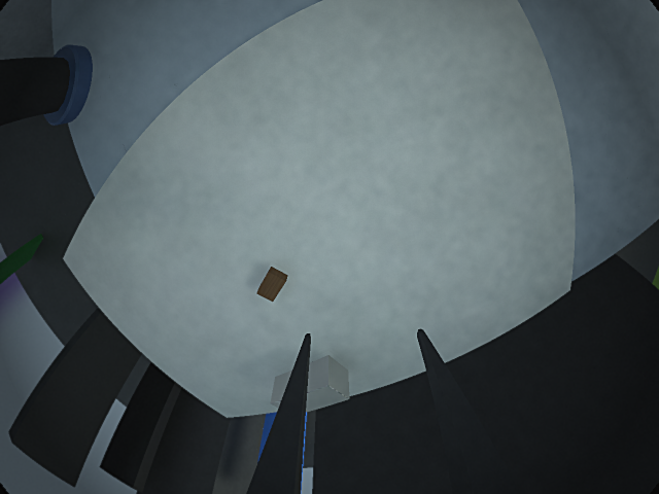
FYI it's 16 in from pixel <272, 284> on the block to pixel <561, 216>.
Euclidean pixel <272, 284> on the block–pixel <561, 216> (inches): 16
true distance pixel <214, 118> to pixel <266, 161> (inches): 3
